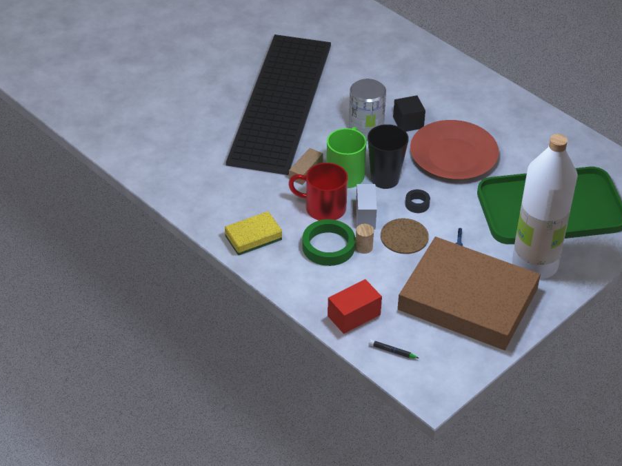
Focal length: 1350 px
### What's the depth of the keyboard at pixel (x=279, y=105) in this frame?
9.4 feet from the camera.

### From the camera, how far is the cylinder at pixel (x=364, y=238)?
8.4 feet.

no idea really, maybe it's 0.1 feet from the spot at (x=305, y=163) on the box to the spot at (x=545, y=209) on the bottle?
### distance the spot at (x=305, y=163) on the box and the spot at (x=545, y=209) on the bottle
My estimate is 1.8 feet.

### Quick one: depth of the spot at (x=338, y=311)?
Around 7.9 feet.

